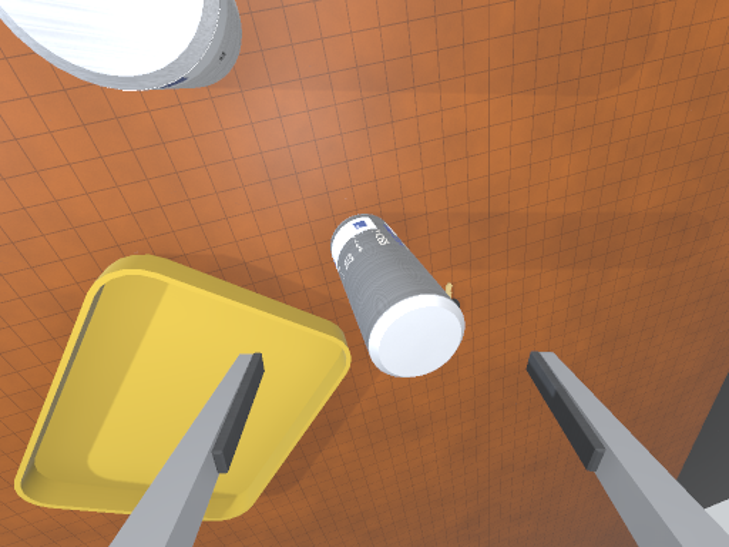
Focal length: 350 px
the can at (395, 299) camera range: 17.3cm.
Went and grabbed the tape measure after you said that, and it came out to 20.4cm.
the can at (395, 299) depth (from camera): 20.4cm.
